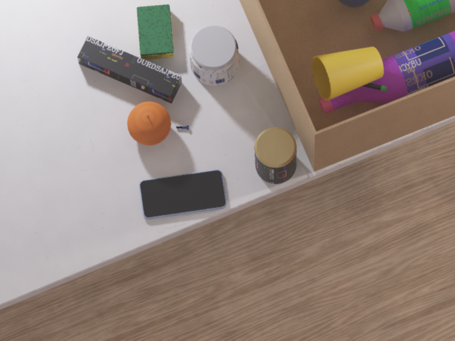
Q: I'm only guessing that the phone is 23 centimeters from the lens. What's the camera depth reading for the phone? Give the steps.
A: Actual size: about 15.0 cm
Edges: (140, 200), (224, 188)
Apparent size = sqrt((224 - 140)^2 + (200 - 188)^2) = 85 px
Focal length: about 3070 px
Depth = focal length * actual size / apparent size = 3070 * 15.0 / 85 = 541.8 cm
